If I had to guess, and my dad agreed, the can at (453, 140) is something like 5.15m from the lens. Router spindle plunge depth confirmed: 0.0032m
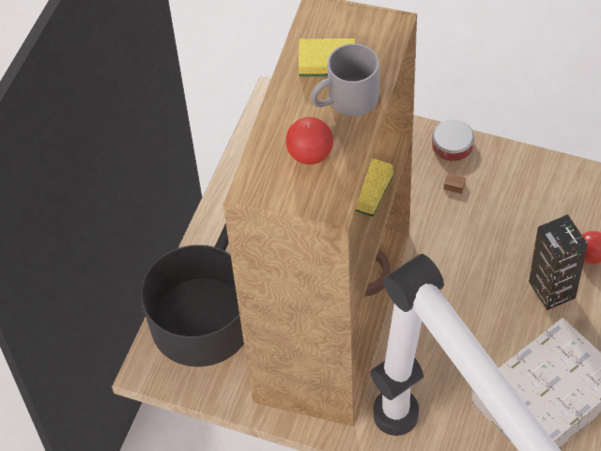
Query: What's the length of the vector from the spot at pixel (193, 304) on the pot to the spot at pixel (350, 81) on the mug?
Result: 0.71m.
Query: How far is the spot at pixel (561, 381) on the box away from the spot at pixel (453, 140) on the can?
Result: 0.59m.
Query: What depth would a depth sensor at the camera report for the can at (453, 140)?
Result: 2.96m.
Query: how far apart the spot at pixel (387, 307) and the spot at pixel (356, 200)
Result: 0.66m.
